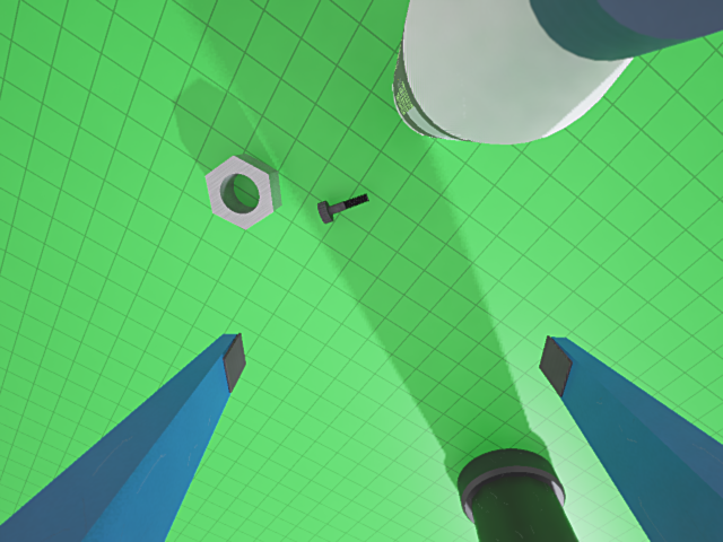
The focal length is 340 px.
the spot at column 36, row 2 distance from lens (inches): 7
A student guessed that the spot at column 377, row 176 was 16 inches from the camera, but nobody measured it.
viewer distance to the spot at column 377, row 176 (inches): 8
